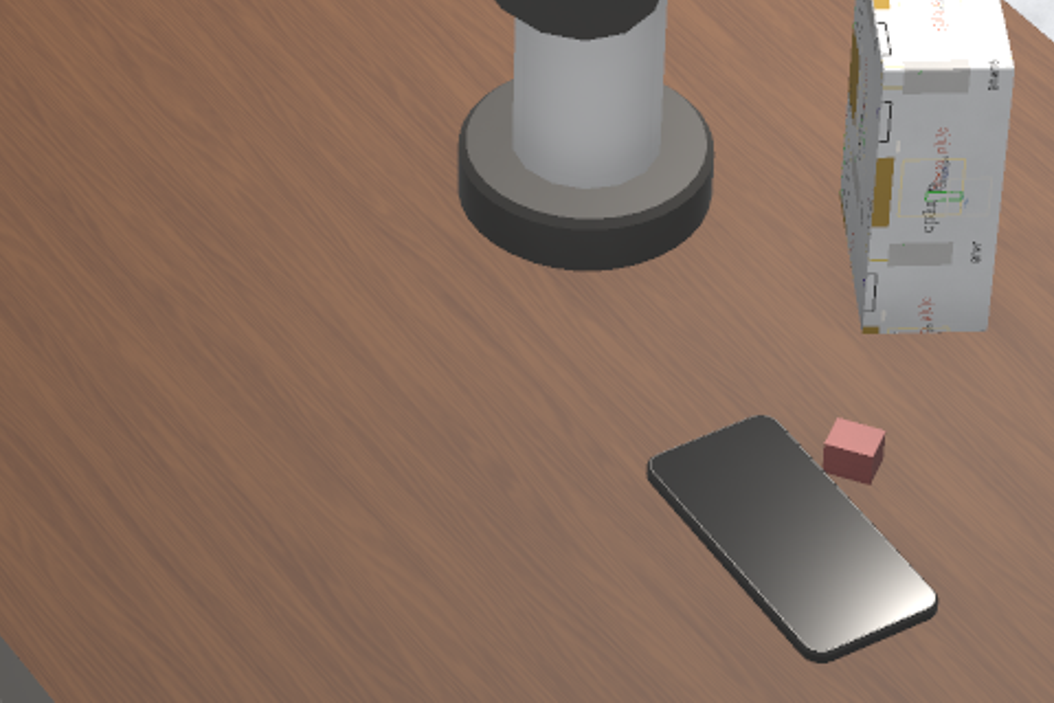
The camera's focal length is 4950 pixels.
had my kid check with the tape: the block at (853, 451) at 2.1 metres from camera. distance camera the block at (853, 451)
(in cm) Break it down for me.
Distance: about 210.0 cm (from the question)
No estimate is needed, so the answer is 210.0 cm.
